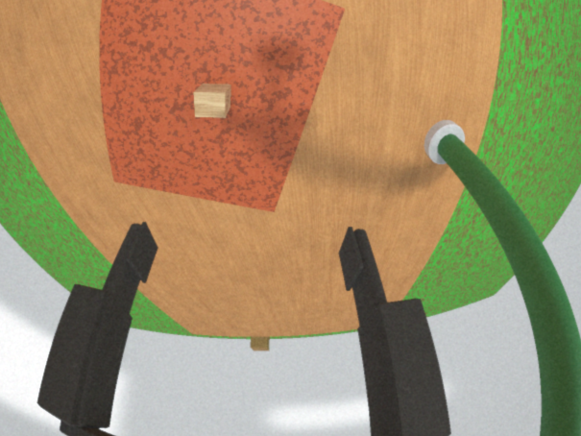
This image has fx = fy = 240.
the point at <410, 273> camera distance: 29.9 in
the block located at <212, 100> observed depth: 11.3 in
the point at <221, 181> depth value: 17.7 in
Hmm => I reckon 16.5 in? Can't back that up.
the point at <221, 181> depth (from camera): 17.7 in
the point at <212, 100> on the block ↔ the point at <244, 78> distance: 2.6 in
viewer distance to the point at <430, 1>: 8.4 in
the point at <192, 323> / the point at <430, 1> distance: 54.9 in
